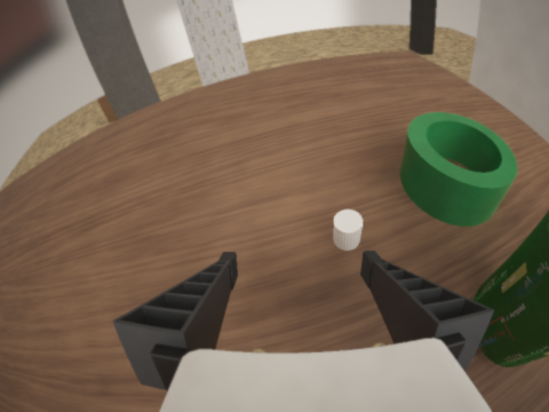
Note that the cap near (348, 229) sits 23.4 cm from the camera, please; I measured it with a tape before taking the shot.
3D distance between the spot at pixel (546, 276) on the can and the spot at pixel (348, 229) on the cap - 17.6 cm.
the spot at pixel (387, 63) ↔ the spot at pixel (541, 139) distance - 45.7 cm.
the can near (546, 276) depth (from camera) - 8.4 cm.
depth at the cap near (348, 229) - 23.4 cm.
